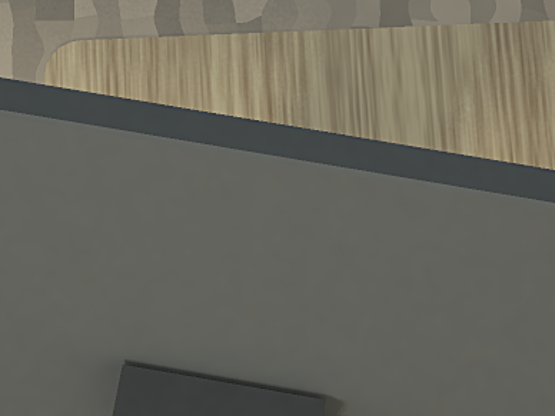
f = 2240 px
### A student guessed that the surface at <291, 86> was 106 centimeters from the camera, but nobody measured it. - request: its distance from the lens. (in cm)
Looks like 92 centimeters.

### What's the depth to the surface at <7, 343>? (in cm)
Roughly 60 centimeters.

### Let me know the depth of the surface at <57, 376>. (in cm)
63 centimeters or so.

